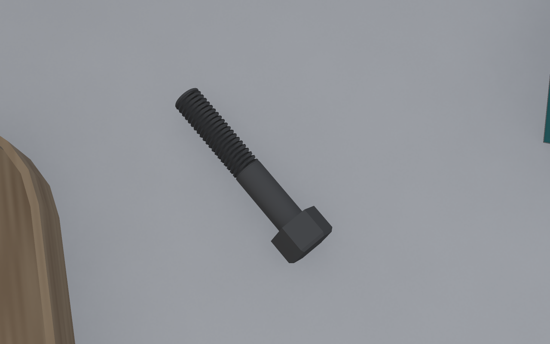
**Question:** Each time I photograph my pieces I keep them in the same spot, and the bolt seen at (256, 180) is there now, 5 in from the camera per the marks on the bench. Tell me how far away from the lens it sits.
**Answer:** It's 5 in away.

